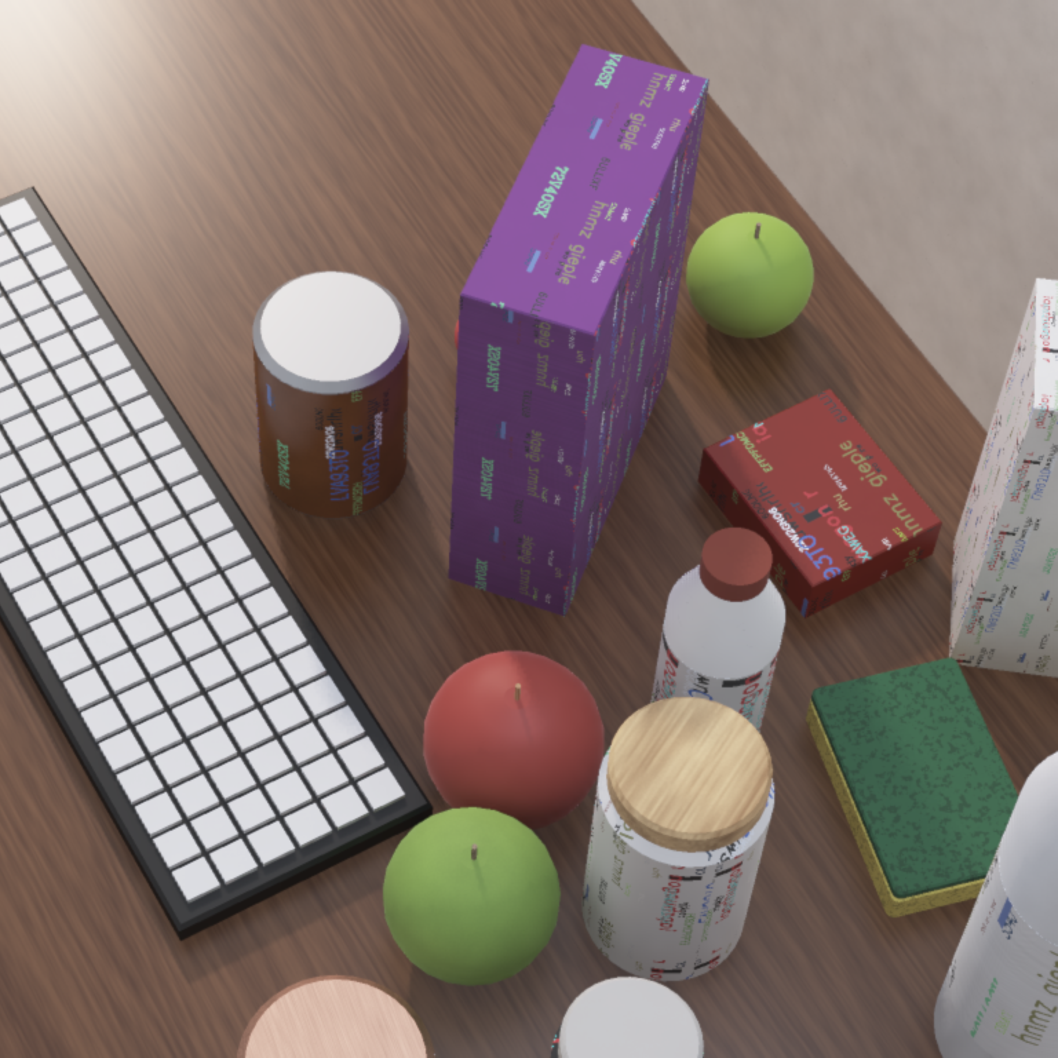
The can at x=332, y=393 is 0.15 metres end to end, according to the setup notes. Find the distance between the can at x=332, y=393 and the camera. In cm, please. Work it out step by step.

True size ≈ 15.0 cm (from the question)
Endpoints: (330, 272), (330, 518)
Apparent size = 518 - 272 = 246 px
Focal length ≈ 2680 px
Distance = focal length * true size / apparent size = 2680 * 15.0 / 246 = 163.4 cm
